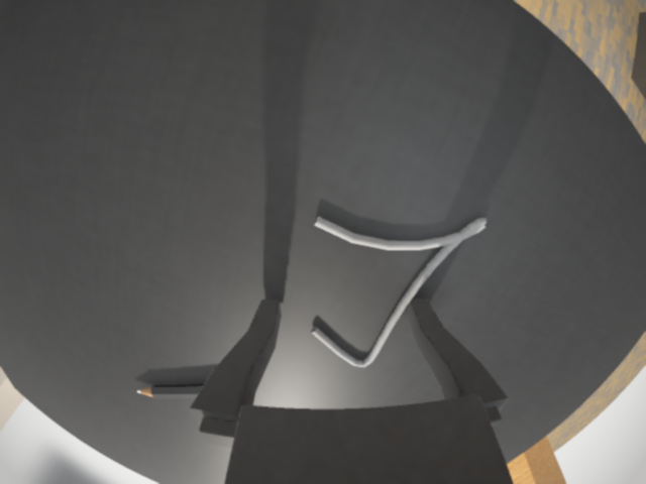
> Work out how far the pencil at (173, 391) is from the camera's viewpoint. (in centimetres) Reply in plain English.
That's 16.4 centimetres.
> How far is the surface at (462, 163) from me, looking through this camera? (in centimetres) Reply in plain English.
That's 10.3 centimetres.
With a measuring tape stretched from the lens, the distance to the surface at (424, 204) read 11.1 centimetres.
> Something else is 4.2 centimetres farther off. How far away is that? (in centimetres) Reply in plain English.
Going by the figure you gave, it's 15.3 centimetres.
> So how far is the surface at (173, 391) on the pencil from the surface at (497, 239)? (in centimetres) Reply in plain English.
Straight line: 22.3 centimetres.
